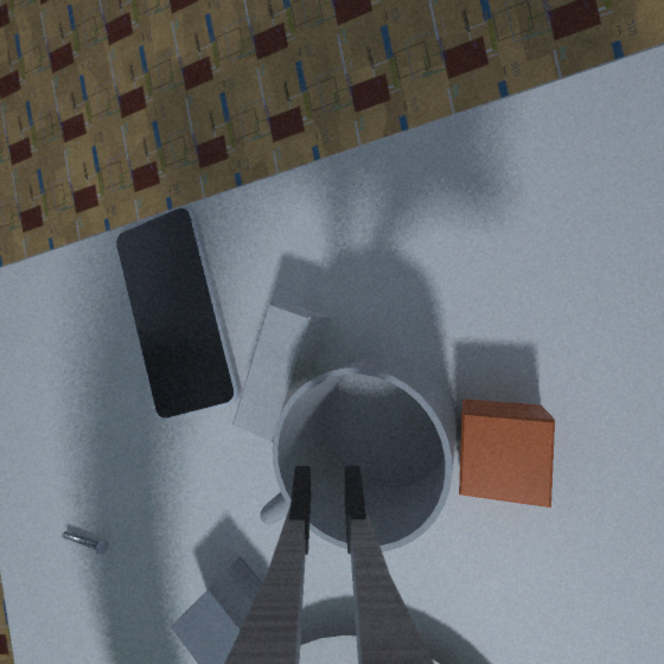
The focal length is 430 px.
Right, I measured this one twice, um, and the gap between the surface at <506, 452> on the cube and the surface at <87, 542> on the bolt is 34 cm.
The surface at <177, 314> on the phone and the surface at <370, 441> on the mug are 17 cm apart.
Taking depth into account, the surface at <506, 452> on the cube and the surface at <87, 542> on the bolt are 34 cm apart.
